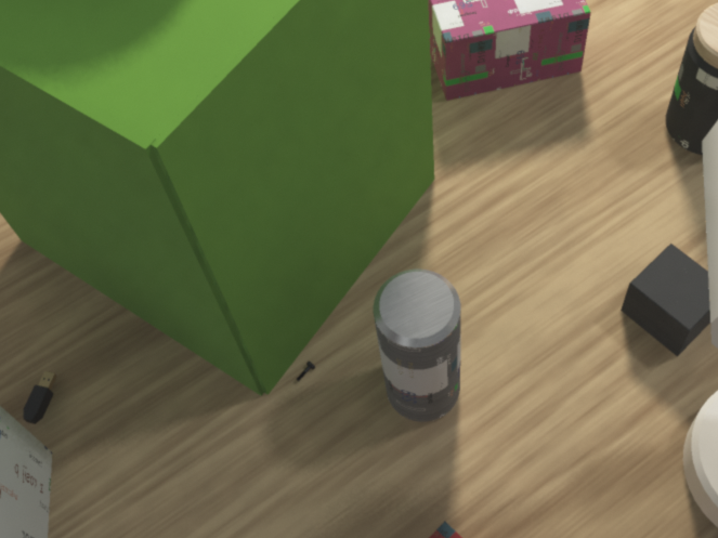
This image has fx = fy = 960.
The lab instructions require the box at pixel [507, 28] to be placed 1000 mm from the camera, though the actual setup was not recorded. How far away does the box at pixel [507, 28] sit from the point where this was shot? About 757 mm.
